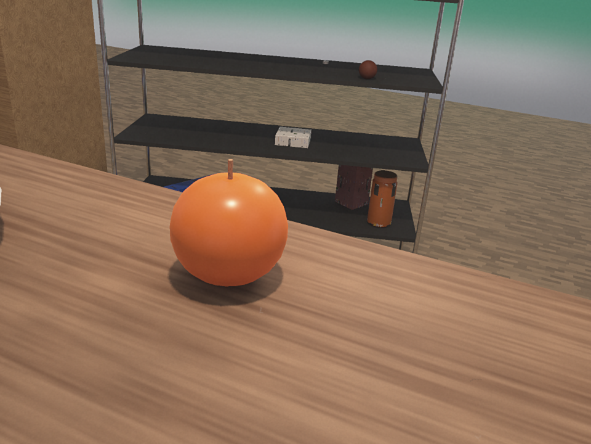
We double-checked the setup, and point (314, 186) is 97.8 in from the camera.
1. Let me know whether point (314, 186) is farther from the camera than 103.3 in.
no
